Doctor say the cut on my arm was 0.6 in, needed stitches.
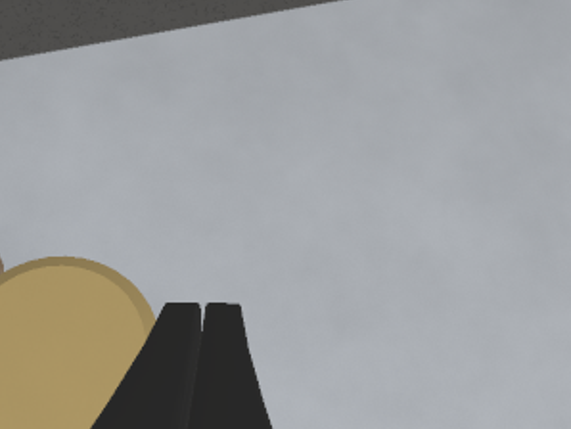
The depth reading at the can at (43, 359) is 8 in.
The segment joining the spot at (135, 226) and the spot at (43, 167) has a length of 2 in.
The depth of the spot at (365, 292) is 14 in.
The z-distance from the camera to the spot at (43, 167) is 14 in.
